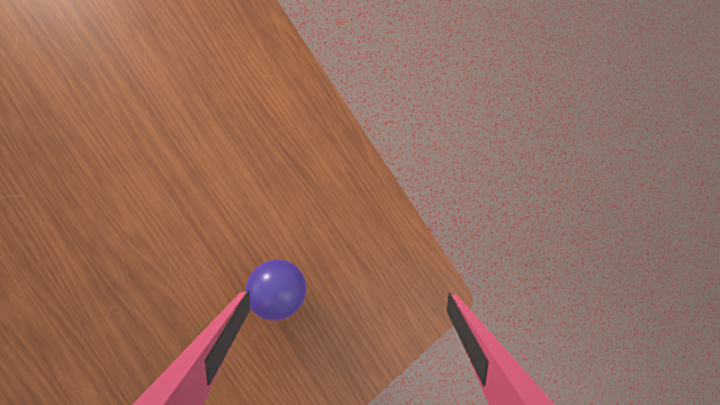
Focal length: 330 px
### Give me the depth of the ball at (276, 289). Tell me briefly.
It's about 0.201 m away.

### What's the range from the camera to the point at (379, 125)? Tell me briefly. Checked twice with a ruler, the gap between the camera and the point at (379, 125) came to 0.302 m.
The answer is 0.302 m.

